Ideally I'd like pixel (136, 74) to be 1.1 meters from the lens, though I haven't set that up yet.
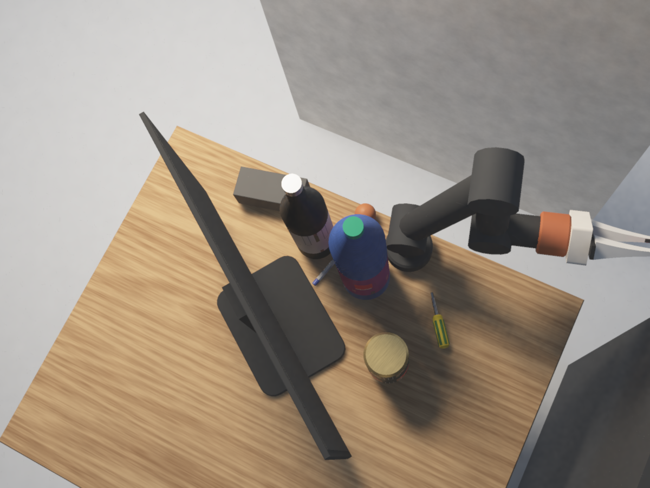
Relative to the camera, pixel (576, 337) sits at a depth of 1.94 meters.
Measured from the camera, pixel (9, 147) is 2.29 meters away.
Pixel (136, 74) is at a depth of 2.31 meters.
